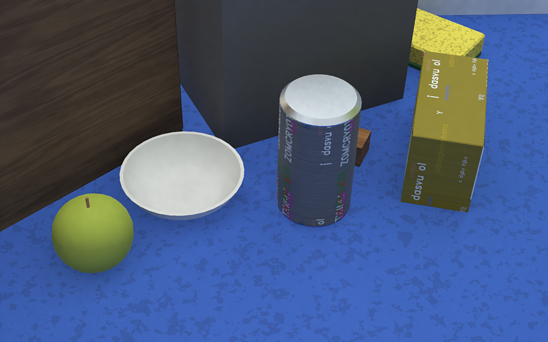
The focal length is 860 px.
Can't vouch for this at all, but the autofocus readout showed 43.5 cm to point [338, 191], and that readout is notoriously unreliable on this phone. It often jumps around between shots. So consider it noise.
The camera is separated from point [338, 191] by 72.1 cm.
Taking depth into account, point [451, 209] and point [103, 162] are 31.7 cm apart.
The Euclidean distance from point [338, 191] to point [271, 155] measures 11.5 cm.
